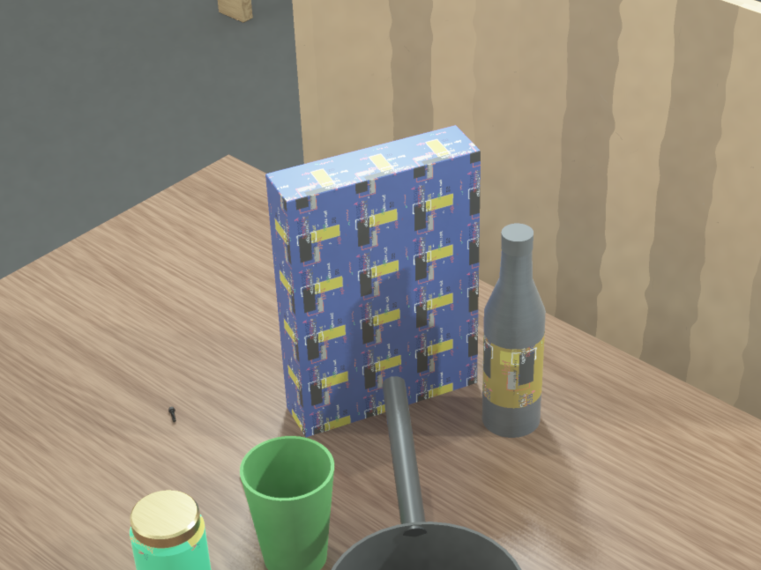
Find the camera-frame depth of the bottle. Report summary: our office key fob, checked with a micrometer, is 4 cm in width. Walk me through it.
Actual span ~ 5.9 cm
Edge pixels: (483, 329), (544, 332)
Span in pixels = sqrt((544 - 483)**2 + (332 - 329)**2) = 61 px
Focal length ~ 1520 px
Depth = focal length * actual span / span in pixels = 1520 * 5.9 / 61 = 147.0 cm
